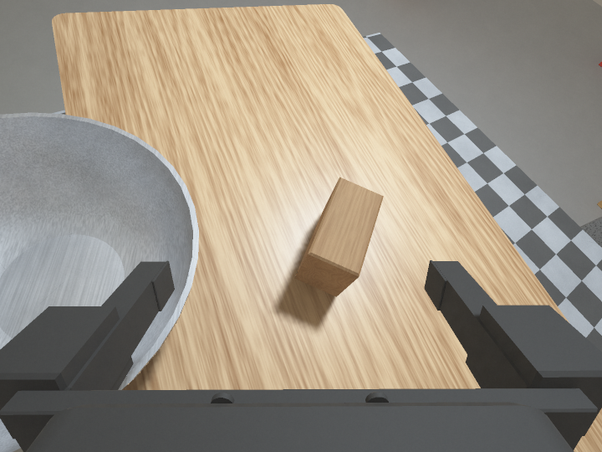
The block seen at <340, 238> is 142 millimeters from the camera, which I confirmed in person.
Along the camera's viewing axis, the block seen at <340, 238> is 142 millimeters out.
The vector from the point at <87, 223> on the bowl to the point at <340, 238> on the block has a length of 127 millimeters.
